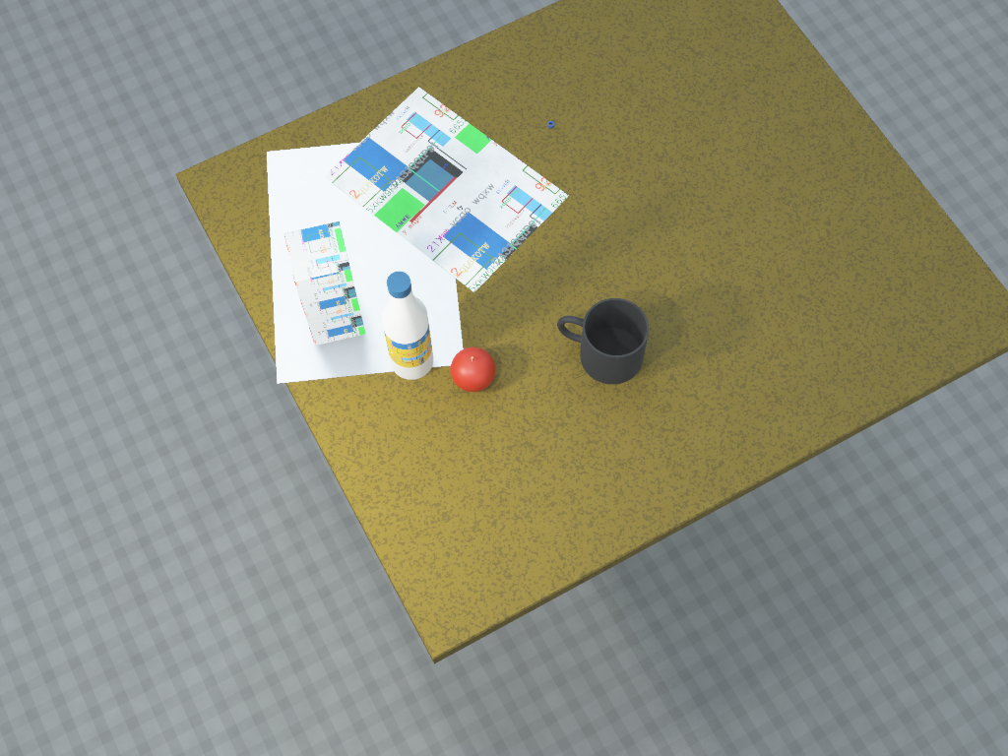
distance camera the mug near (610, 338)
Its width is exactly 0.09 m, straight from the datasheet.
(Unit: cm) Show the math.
Real size ≈ 9.0 cm, as given
Endpoints: (580, 354), (648, 327)
Apparent size = √((648 - 580)² + (354 - 327)²) = 73 px
Focal length ≈ 1380 px
Distance = focal length · real size / apparent size = 1380 · 9.0 / 73 = 170.1 cm
